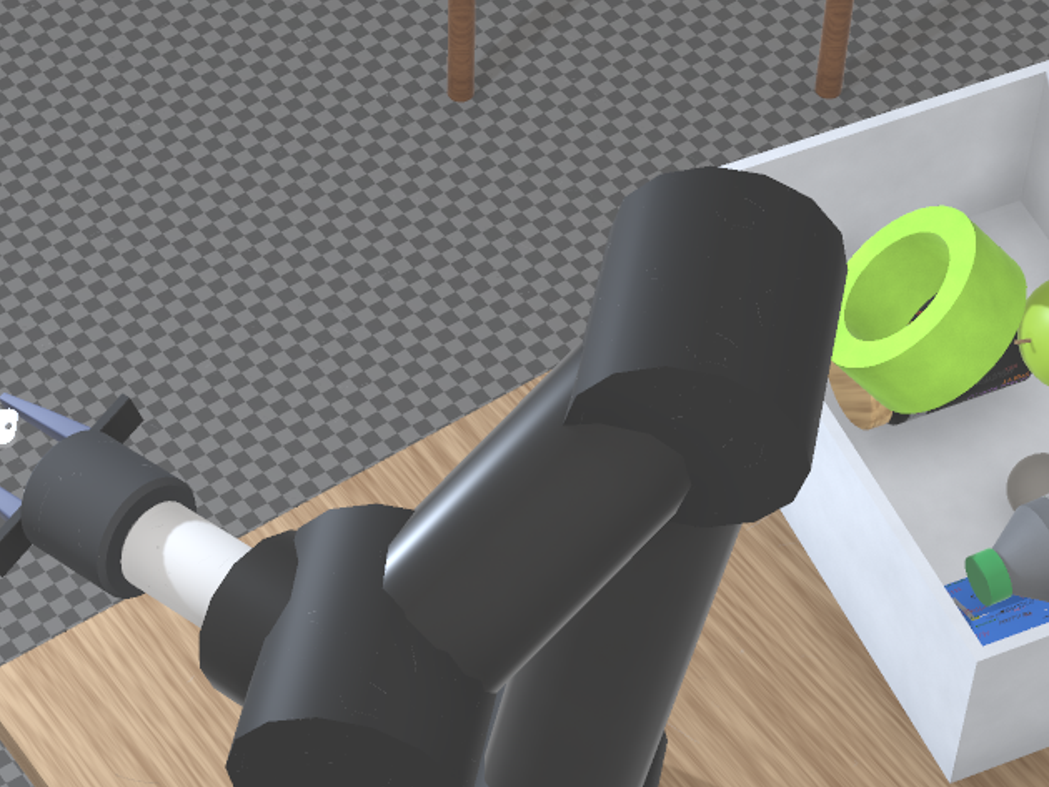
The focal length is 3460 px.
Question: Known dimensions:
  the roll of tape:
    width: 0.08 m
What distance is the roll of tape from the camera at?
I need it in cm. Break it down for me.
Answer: Physical span = 8.0 cm (given)
Endpoints: (856, 381), (989, 239)
Apparent span = √((989 − 856)² + (381 − 239)²) = 195 px
Depth = focal length × physical span / apparent span = 3460 × 8.0 / 195 = 141.9 cm
